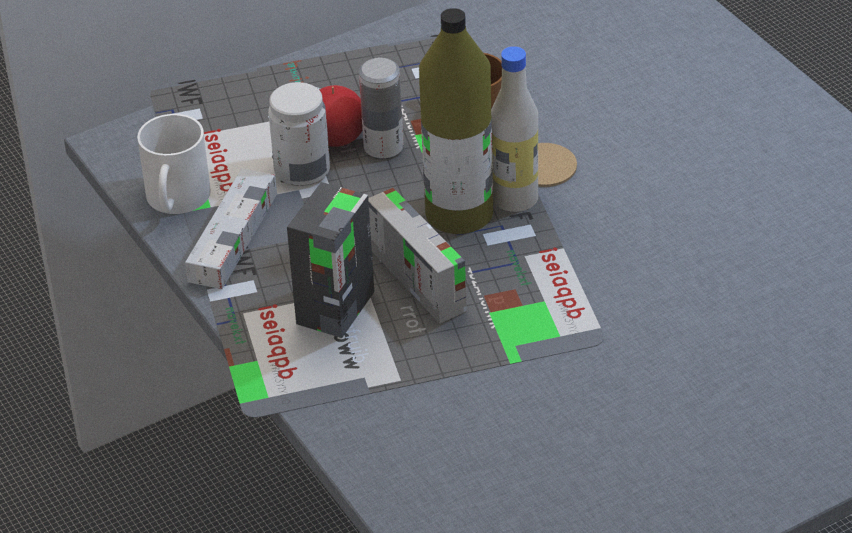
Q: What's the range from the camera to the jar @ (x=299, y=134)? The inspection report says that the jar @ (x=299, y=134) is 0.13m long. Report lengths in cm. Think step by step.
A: Actual span = 13.0 cm (as stated)
Endpoints: (294, 82), (304, 185)
Span in pixels = √((304 − 294)² + (185 − 82)²) = 103 px
Focal length ≈ 2370 px
Depth = focal length × actual span ÷ span in pixels = 2370 × 13.0 ÷ 103 = 299.1 cm
